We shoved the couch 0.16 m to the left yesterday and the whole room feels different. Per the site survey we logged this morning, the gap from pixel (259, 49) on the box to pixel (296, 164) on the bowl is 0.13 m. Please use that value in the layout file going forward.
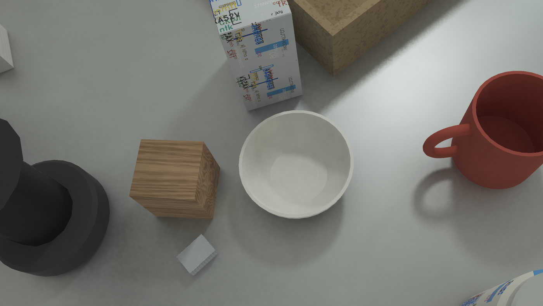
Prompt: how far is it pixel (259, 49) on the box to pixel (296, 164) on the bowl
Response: 0.13 m

